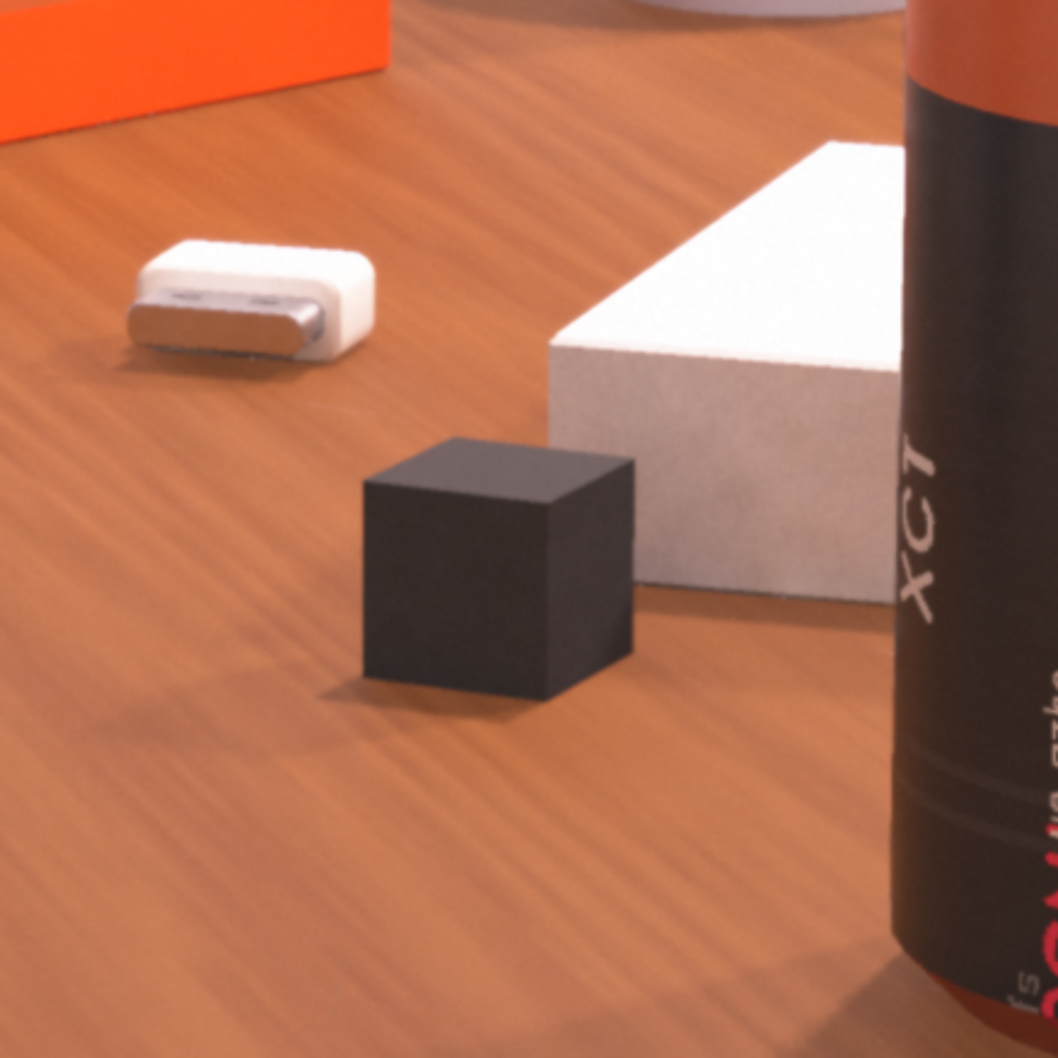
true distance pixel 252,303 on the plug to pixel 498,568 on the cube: 15 centimetres
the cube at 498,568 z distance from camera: 75.7 centimetres
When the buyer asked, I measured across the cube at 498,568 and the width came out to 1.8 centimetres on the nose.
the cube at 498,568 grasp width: 1.8 centimetres
